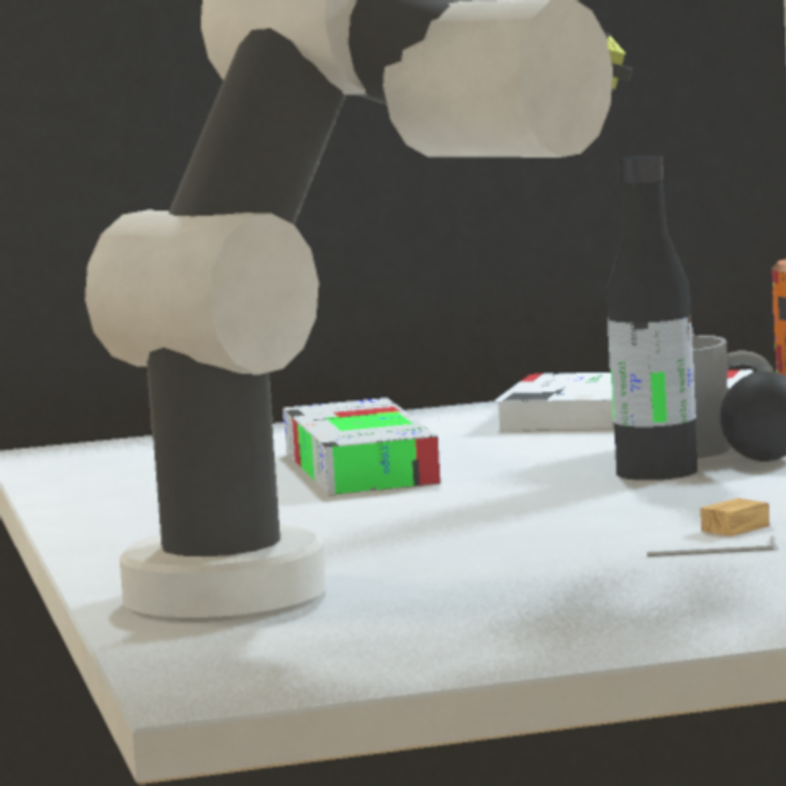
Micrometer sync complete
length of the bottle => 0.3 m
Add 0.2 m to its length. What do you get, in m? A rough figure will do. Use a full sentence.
That would be 0.5 m.
